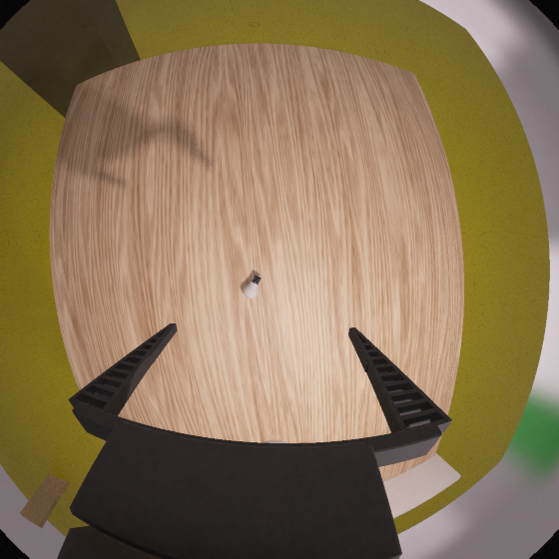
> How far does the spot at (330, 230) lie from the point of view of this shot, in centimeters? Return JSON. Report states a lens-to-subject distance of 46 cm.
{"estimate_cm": 46}
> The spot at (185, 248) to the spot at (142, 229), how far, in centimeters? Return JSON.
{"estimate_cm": 10.2}
